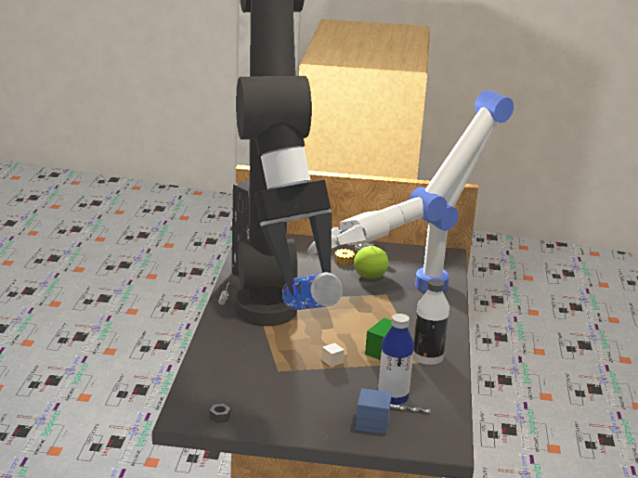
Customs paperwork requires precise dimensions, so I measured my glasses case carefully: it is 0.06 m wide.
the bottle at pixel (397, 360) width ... 0.05 m
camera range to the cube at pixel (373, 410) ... 1.83 m
